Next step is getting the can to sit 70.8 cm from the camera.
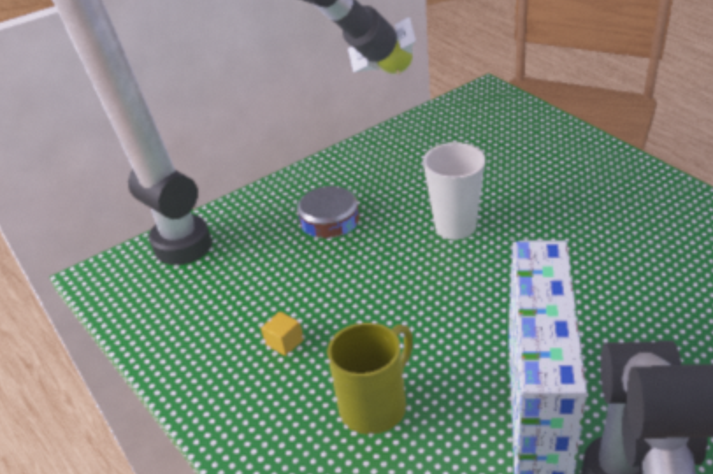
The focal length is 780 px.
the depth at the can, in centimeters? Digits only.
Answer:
108.2
